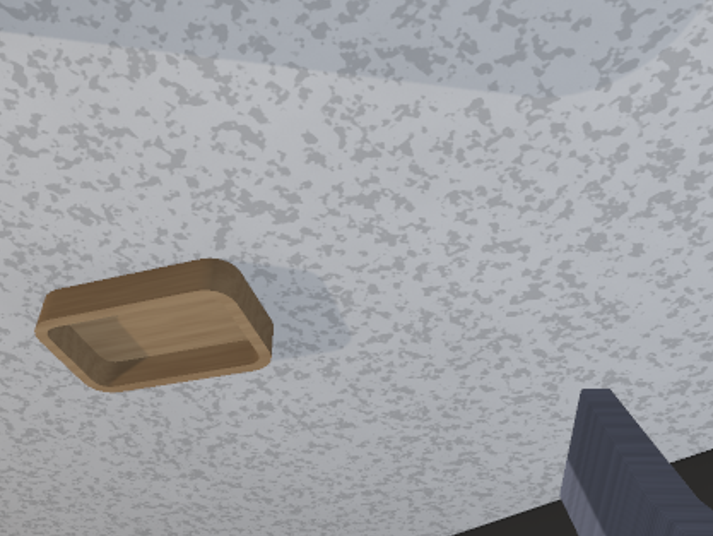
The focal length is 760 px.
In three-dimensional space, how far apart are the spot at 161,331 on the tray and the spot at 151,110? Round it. approx 14 centimeters
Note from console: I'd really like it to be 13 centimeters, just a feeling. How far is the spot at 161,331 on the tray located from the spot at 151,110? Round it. Approximately 14 centimeters.
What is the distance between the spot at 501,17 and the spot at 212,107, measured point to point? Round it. They're about 10 centimeters apart.
